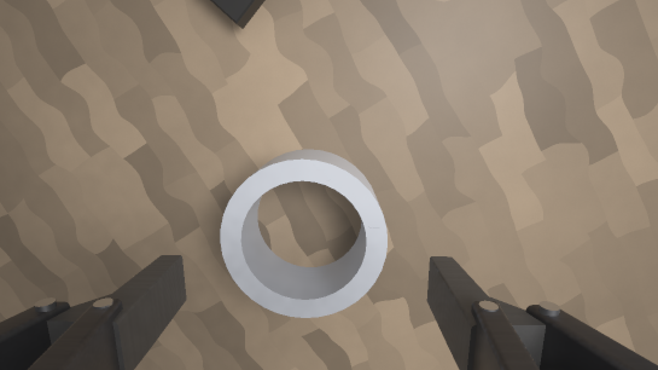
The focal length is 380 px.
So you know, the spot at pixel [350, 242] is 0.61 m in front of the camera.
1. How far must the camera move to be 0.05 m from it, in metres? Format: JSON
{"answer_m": 0.56}
